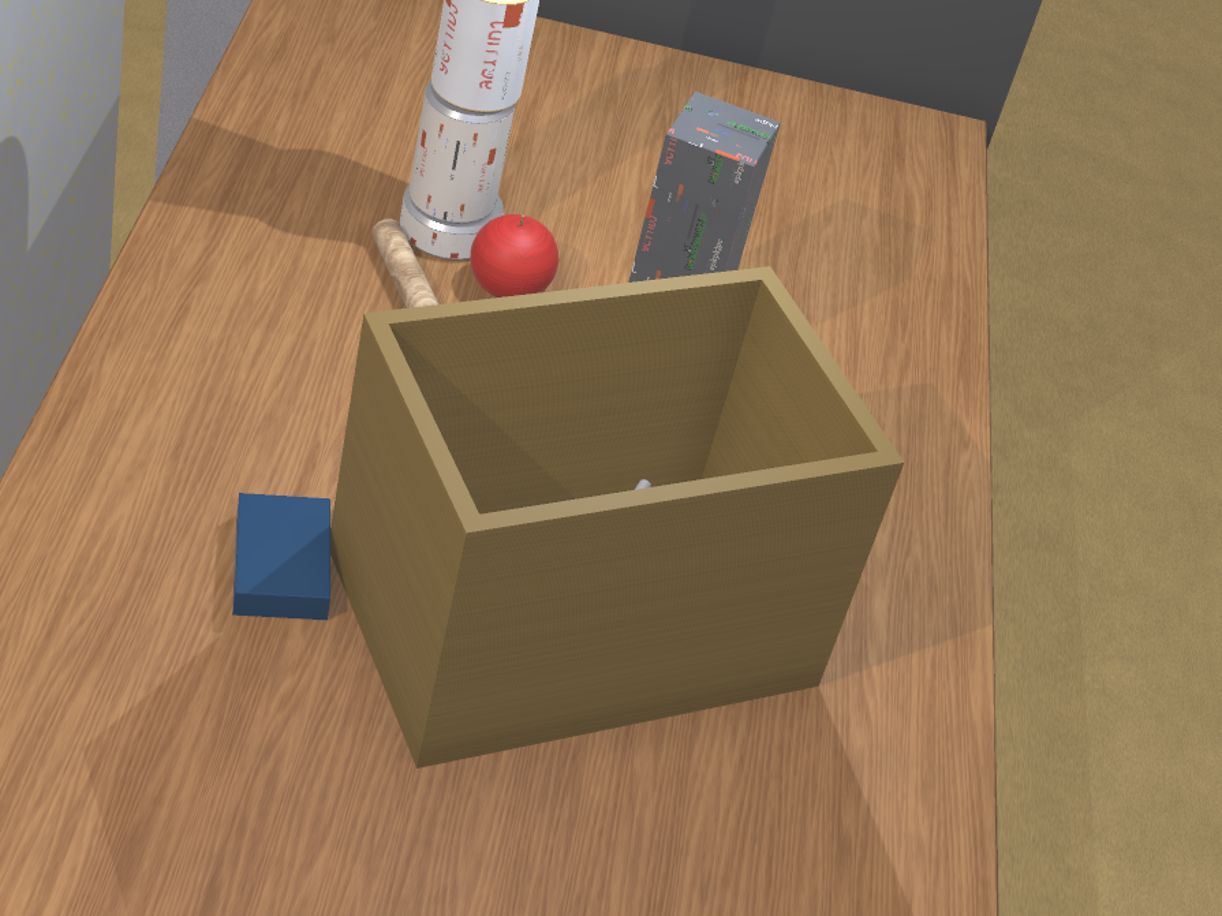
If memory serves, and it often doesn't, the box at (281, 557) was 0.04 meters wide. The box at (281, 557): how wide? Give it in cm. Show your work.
Depth ≈ 147.8 cm
Endpoints: (235, 554), (329, 558)
Size in the image = √((329 - 235)² + (558 - 554)²) = 94 px
Focal length ≈ 2140 px
True size = depth × size in the image / focal length = 147.8 × 94 / 2140 = 6.5 cm
